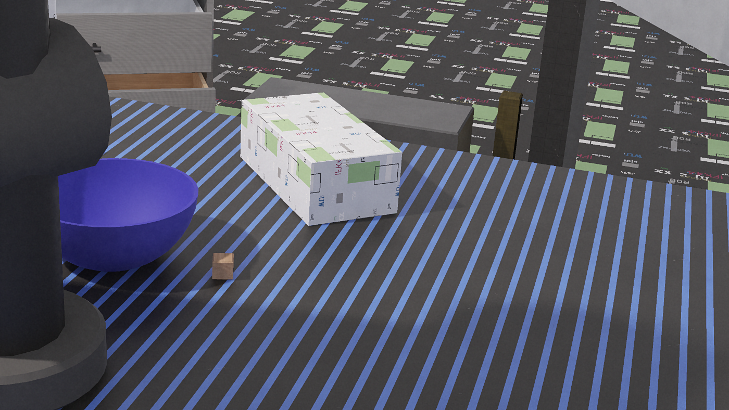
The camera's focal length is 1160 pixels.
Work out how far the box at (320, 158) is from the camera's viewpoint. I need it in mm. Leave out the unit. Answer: 1050
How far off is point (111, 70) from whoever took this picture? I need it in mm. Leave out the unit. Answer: 2210
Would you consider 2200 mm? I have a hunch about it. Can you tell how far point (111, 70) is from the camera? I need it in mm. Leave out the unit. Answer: 2210
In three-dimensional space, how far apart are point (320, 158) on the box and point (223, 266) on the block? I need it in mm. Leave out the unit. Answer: 154
